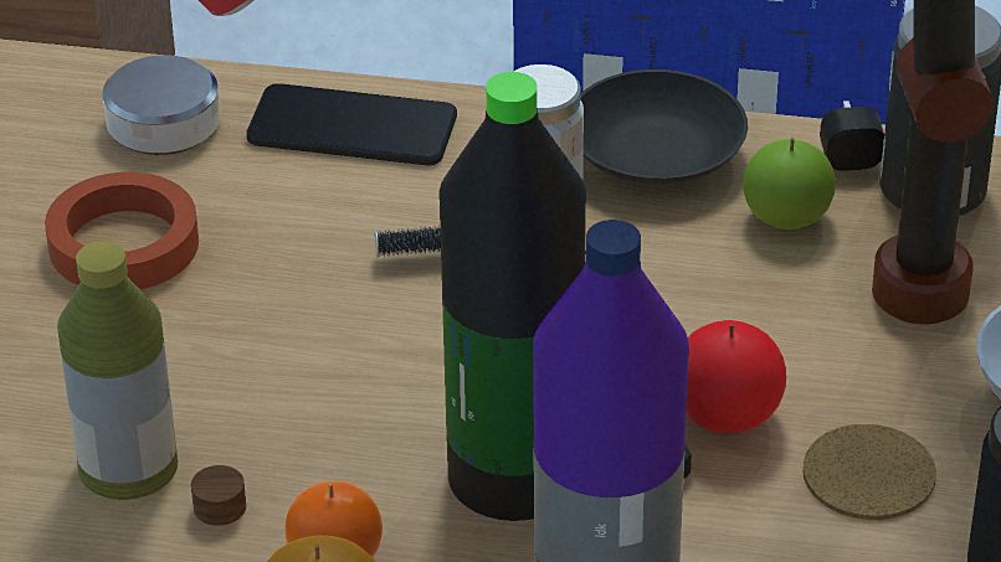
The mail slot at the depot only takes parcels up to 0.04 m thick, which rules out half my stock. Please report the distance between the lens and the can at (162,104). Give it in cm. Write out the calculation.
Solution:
True size ≈ 8.3 cm
Edges: (105, 111), (219, 98)
Size in the image = √((219 - 105)² + (111 - 98)²) = 115 px
Focal length ≈ 2910 px
Distance = focal length · true size / size in the image = 2910 · 8.3 / 115 = 210.0 cm
